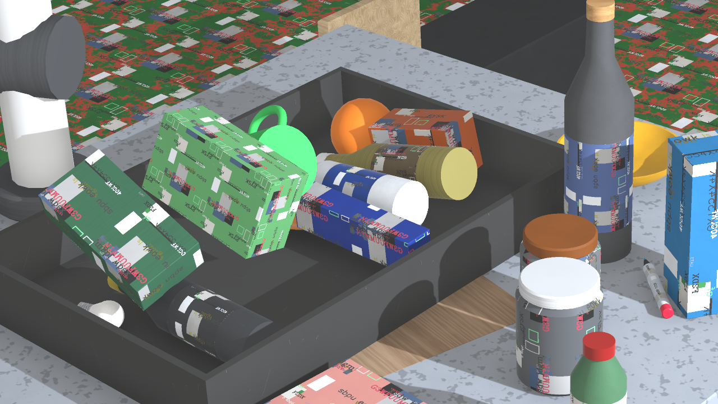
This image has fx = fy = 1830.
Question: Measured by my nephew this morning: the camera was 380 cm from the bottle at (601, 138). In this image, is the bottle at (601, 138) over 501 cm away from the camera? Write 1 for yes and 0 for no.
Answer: 0

